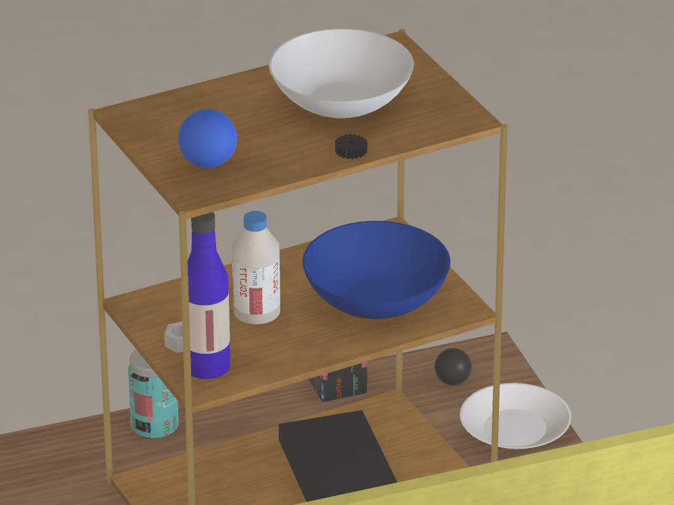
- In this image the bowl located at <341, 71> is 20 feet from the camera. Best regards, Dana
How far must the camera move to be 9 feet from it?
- 11 feet
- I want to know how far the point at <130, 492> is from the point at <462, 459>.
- about 2 feet
